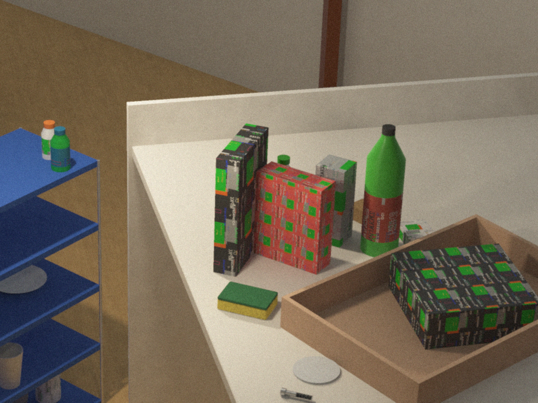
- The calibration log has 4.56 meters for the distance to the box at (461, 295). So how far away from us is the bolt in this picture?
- The camera is 4.28 meters from the bolt.
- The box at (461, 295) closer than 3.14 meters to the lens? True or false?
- False.
